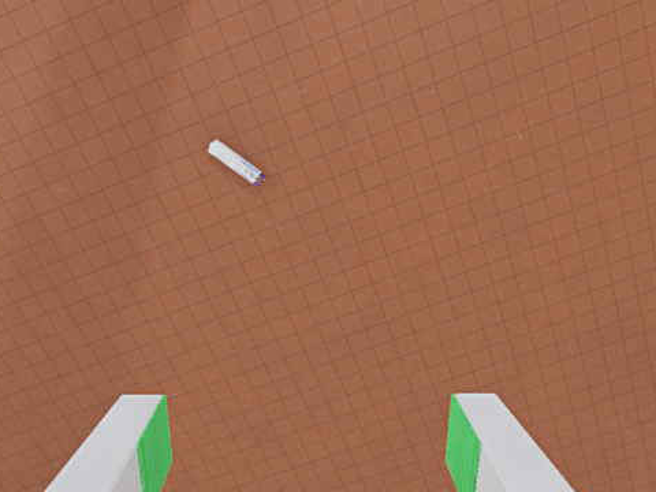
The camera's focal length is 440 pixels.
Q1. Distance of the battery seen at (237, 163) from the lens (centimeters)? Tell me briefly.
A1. Close to 30.9 cm.

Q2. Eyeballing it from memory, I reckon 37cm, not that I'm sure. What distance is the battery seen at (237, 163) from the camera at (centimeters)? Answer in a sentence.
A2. Its depth is about 30.9 cm.

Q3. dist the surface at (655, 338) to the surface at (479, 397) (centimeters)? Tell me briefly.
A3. Roughly 37.5 cm in a straight line.

